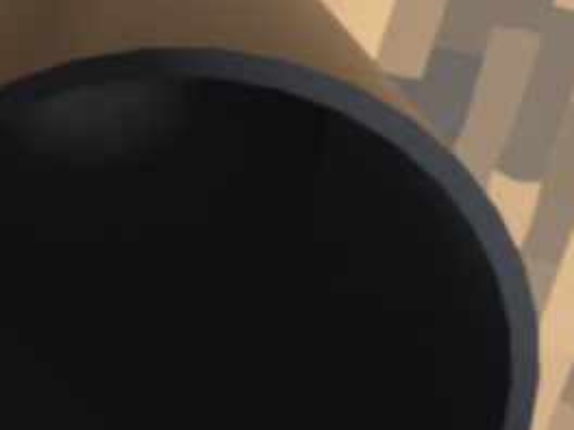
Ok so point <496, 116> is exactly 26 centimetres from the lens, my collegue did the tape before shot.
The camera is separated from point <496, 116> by 26 centimetres.
